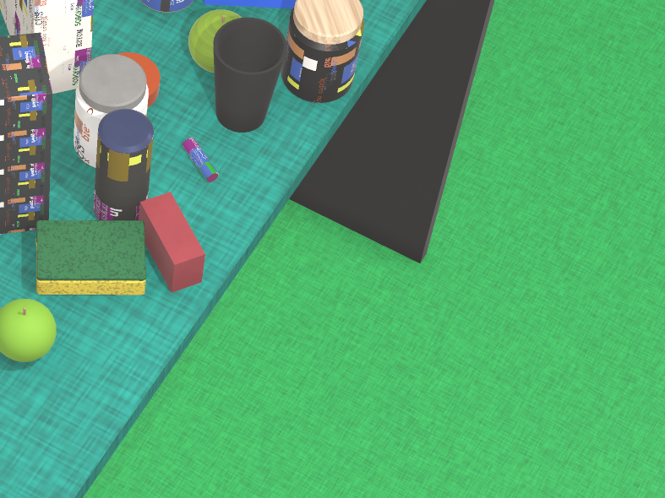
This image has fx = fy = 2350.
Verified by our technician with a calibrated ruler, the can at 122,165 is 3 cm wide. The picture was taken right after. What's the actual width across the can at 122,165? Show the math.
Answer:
Physical span: about 3.0 cm, as given
Answer: 3.0 cm
